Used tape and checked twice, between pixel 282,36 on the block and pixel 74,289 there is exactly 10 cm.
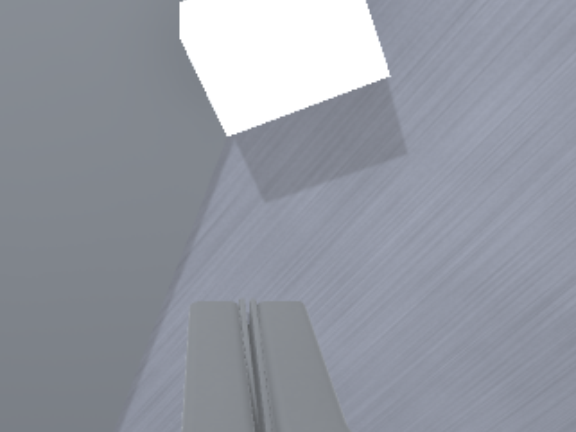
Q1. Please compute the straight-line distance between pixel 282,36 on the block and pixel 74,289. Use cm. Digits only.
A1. 10

